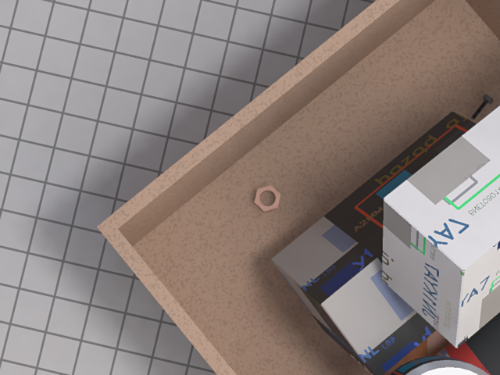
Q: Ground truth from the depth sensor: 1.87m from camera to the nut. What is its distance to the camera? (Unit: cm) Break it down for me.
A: Distance = 187.0 cm (given)
No estimate is needed, so the answer is 187.0 cm.
